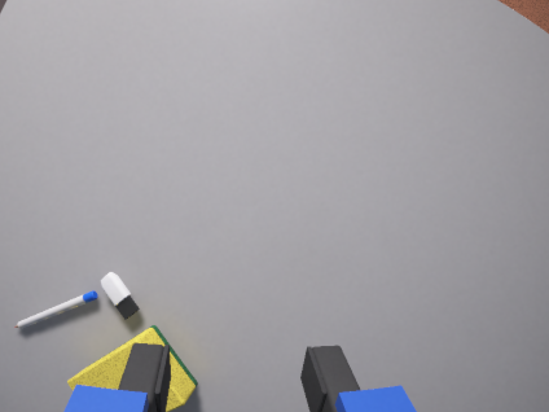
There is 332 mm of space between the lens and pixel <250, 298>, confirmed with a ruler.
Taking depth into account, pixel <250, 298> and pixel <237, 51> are 249 mm apart.
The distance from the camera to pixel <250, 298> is 332 mm.
